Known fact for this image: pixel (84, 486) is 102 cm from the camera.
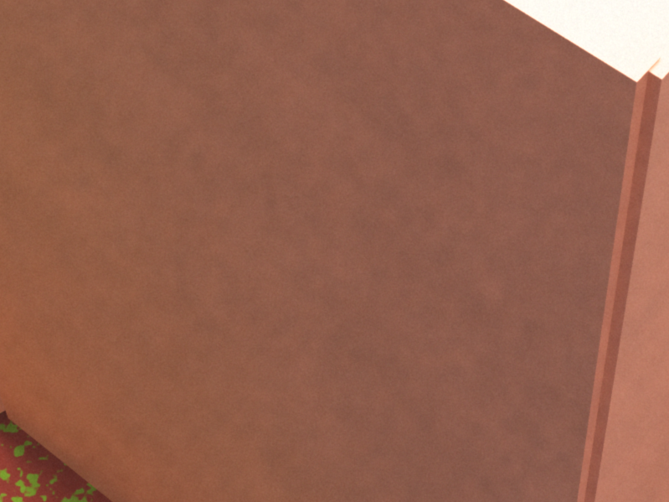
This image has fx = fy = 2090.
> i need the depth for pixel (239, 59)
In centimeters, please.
58.3 cm
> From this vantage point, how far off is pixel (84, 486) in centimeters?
102 cm
